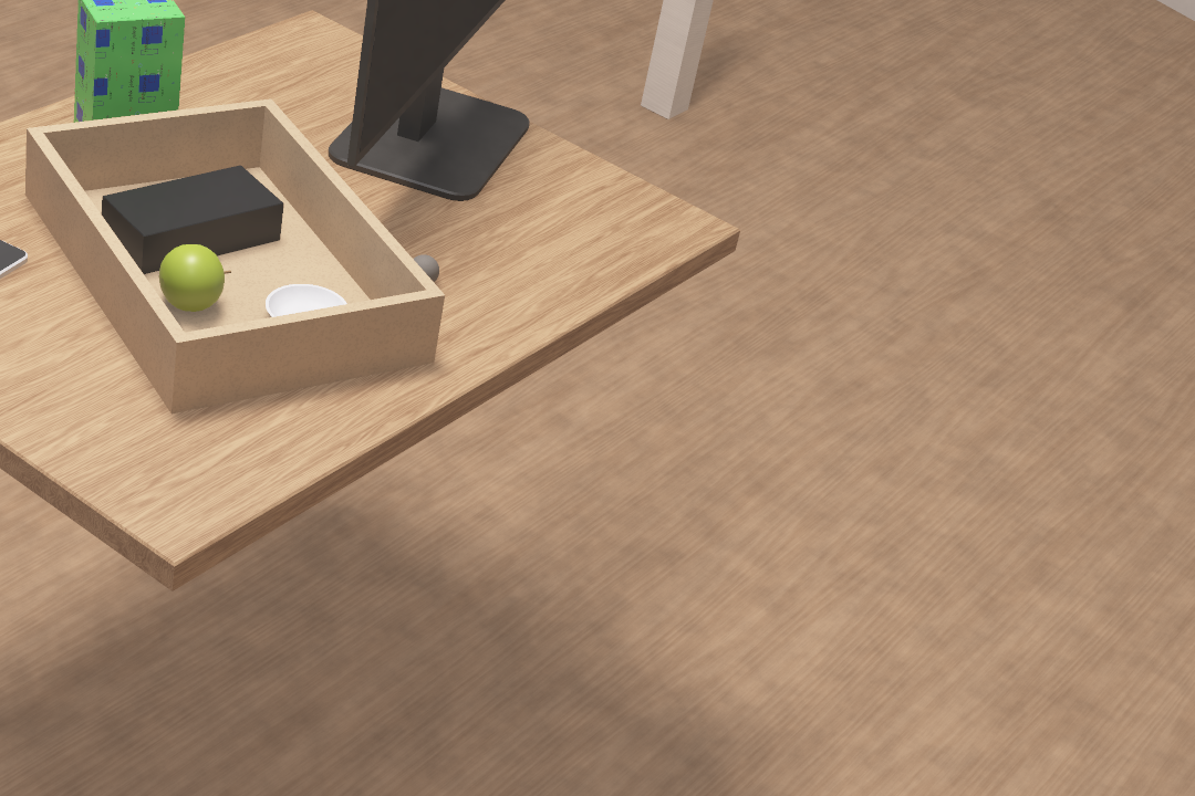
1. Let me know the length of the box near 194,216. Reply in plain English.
The longest visible dimension of the box near 194,216 is 16 cm.
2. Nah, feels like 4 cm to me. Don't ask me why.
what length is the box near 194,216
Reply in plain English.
Along its longest axis, the box near 194,216 measures 16 cm.
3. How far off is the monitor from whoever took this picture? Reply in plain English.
The distance from the camera to the monitor is 226 cm.
